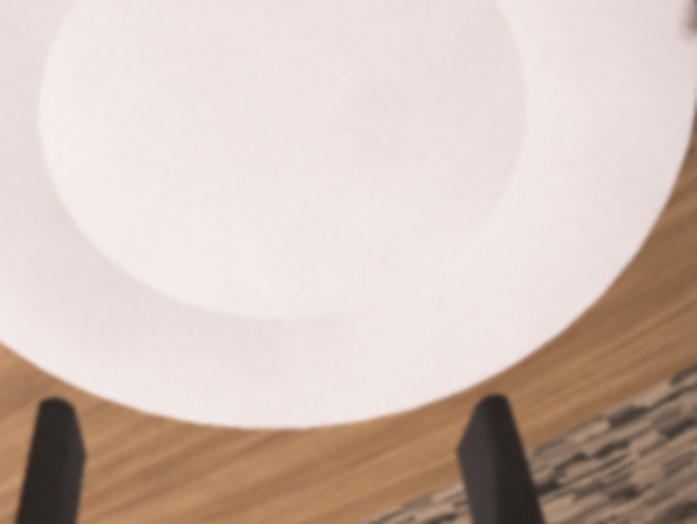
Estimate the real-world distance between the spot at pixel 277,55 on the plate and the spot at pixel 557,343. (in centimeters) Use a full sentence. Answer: Taking depth into account, the spot at pixel 277,55 on the plate and the spot at pixel 557,343 are 17.5 cm apart.
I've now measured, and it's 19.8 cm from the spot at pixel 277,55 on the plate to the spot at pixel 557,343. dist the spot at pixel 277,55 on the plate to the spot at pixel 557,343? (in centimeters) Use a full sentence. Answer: The 3D distance between the spot at pixel 277,55 on the plate and the spot at pixel 557,343 comes to 19.8 cm.
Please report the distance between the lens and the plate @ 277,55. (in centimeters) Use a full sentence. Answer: The plate @ 277,55 sits 21.5 cm from the camera.
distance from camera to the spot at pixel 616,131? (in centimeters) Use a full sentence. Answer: The range from the camera to the spot at pixel 616,131 is 23.8 cm.
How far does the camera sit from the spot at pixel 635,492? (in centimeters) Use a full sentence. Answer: The camera depth at the spot at pixel 635,492 is 222.3 cm.
